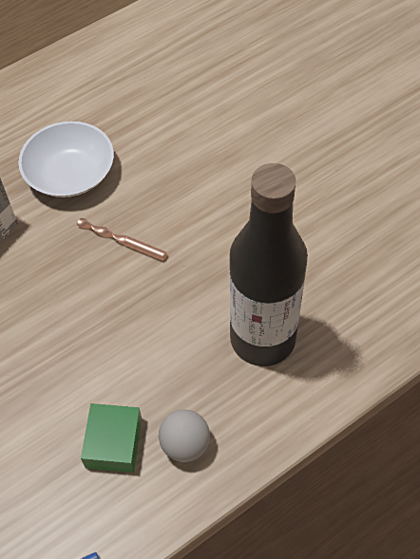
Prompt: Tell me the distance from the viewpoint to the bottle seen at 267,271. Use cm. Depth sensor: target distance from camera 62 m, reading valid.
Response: It looks closer to 61.5 cm, so I'd double-check that 62 m.

